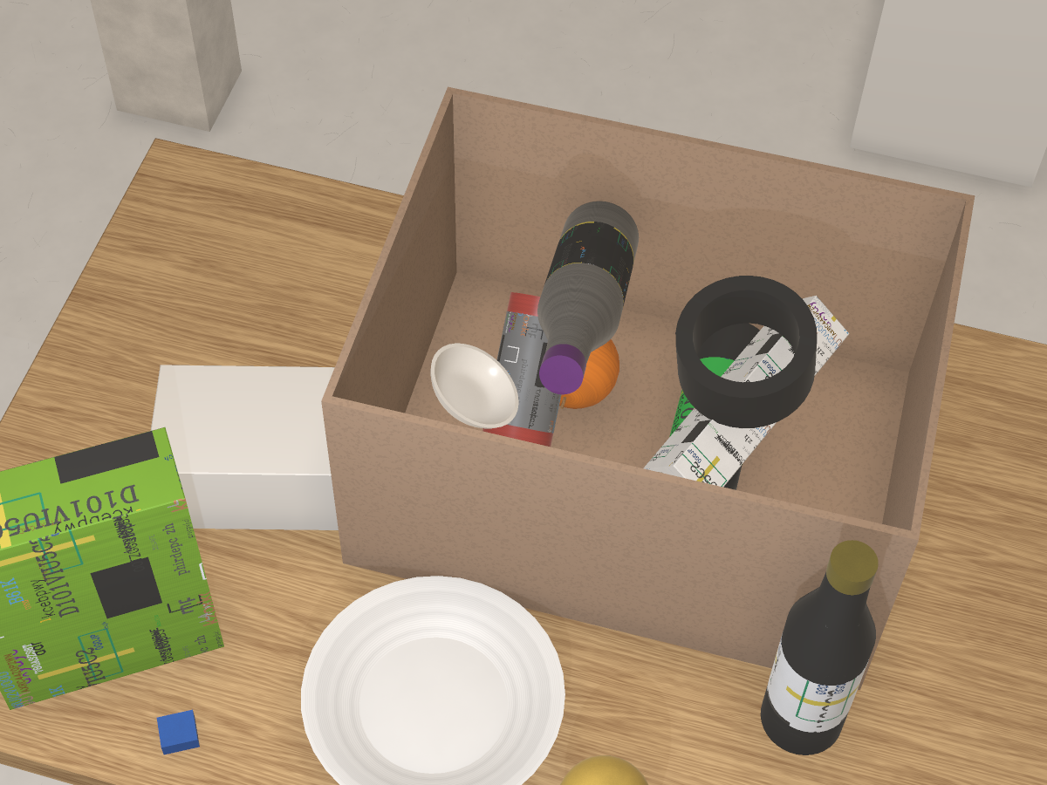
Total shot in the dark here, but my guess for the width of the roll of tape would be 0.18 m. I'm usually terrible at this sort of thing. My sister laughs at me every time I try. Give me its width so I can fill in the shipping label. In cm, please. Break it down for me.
Depth ≈ 129.2 cm
Edge pixels: (676, 351), (816, 351)
Span in pixels = 816 - 676 = 140 px
Focal length ≈ 1810 px
Physical span = depth · span in pixels / focal length = 129.2 · 140 / 1810 = 10.0 cm
